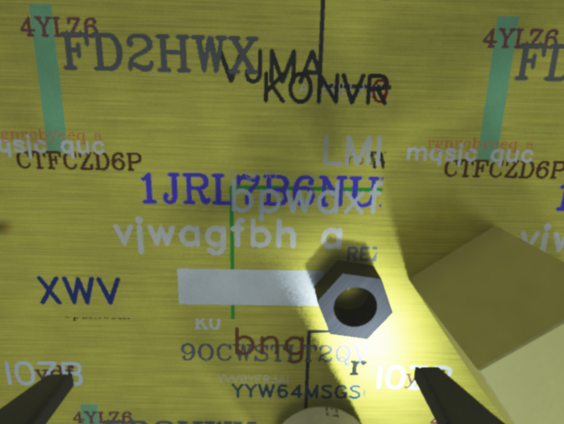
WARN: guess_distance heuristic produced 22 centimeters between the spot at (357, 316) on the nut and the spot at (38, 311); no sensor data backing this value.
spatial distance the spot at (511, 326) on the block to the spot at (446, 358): 9 centimeters
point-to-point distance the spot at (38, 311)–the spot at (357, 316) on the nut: 16 centimeters
